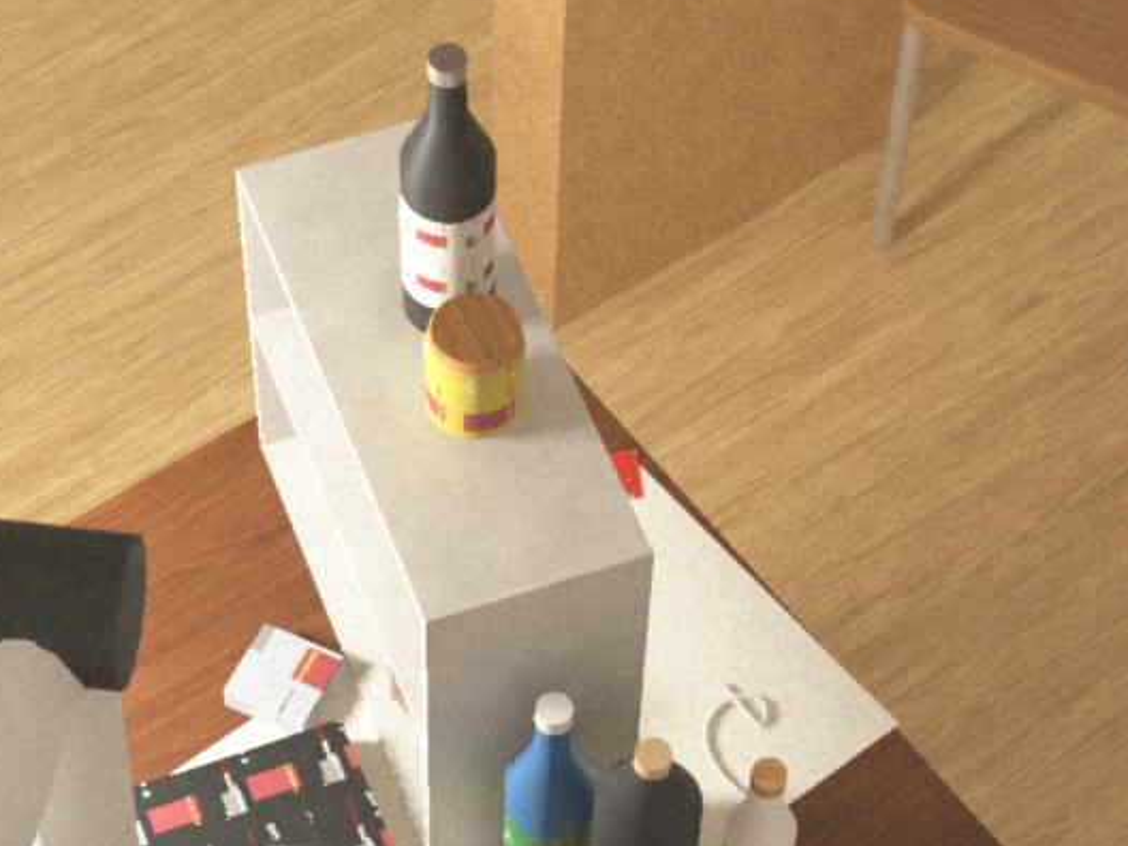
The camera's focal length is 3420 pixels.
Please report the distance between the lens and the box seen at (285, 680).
10.1 ft
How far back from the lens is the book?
9.8 ft
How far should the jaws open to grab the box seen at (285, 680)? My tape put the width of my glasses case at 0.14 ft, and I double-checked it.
0.3 ft
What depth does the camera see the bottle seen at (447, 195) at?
8.7 ft
